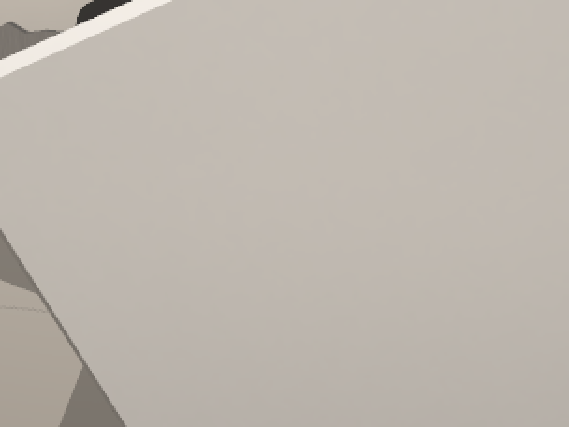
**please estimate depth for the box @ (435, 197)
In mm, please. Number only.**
37

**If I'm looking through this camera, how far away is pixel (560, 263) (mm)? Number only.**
38

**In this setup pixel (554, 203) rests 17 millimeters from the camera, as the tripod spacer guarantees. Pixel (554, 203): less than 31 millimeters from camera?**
Yep

